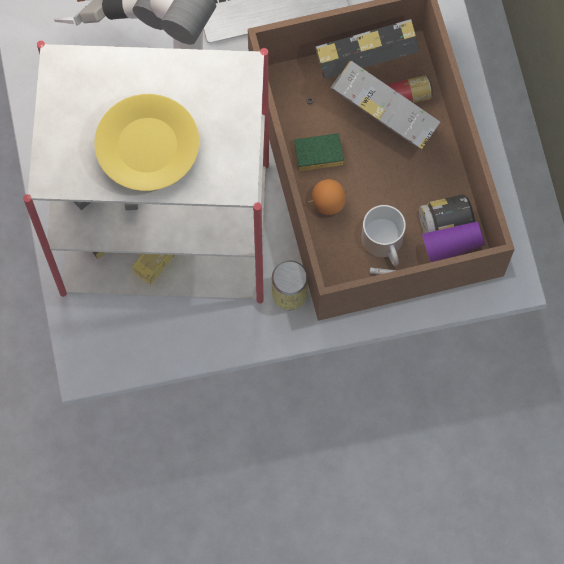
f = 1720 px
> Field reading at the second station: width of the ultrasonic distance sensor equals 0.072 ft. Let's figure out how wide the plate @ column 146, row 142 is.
0.6 ft
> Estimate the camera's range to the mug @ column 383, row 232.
11.8 ft
